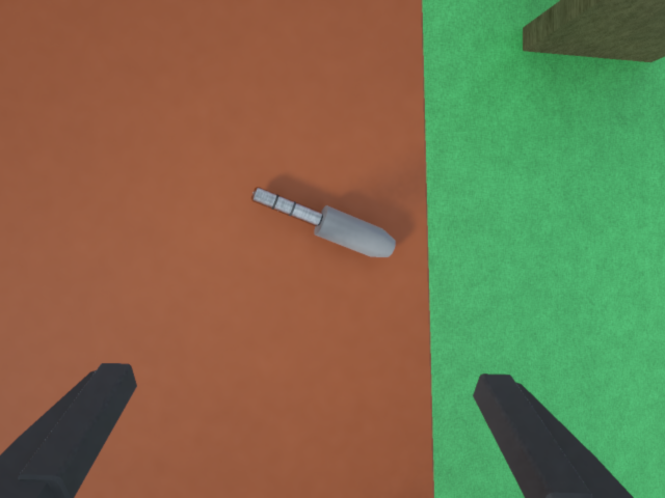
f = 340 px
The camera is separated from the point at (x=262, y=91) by 139 millimeters.
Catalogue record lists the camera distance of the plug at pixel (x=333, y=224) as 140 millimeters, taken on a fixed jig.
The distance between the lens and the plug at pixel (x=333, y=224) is 140 millimeters.
